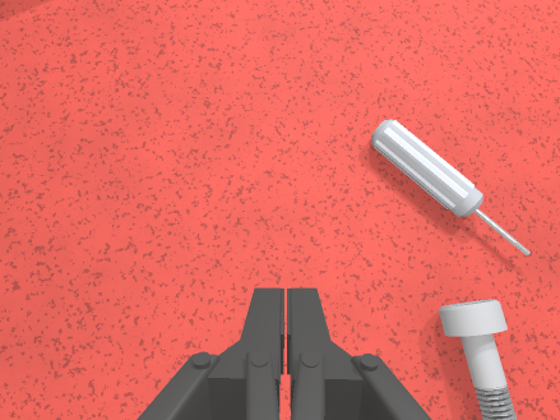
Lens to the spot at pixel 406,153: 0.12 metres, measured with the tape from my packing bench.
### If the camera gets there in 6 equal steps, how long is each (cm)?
2 cm

